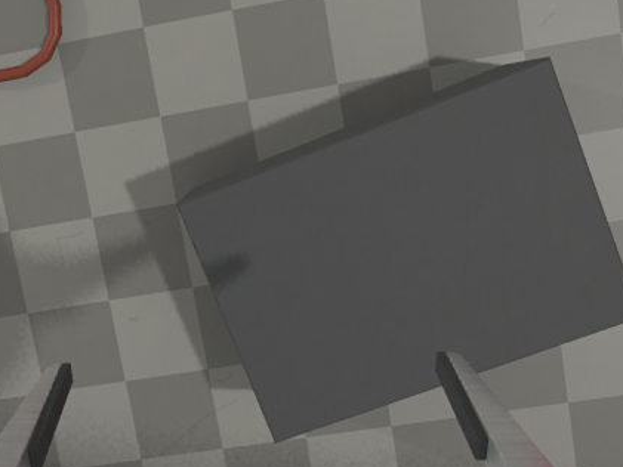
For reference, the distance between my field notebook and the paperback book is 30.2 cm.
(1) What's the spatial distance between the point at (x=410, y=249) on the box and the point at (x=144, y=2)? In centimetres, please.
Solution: It's about 12 cm.
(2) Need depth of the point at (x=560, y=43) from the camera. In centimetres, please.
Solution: Looks like 24.5 cm.
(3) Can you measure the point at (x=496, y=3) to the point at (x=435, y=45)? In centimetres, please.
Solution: Estimated: 2.3 cm.
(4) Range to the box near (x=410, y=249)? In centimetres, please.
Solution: Roughly 21.1 cm.
